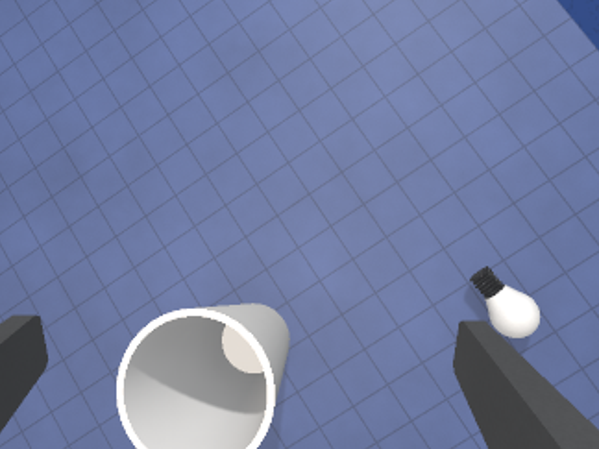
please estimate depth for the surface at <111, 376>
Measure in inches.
approximately 12.1 inches
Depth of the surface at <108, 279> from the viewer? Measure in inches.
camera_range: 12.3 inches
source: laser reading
12.3 inches
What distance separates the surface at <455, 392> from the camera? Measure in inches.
approximately 11 inches
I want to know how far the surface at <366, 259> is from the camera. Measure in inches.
approximately 11.5 inches
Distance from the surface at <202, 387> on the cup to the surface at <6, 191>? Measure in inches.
approximately 8.3 inches
